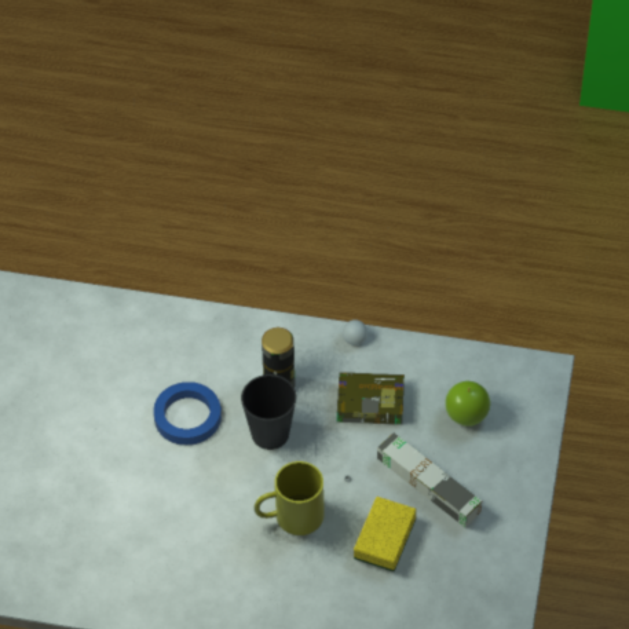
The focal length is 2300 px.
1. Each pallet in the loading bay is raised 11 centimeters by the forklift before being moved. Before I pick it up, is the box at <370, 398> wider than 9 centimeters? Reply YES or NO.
YES
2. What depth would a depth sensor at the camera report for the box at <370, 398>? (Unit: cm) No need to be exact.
379 centimeters
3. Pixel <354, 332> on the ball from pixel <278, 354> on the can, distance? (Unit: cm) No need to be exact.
19 centimeters
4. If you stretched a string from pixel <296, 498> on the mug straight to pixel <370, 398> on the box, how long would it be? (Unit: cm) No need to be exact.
22 centimeters
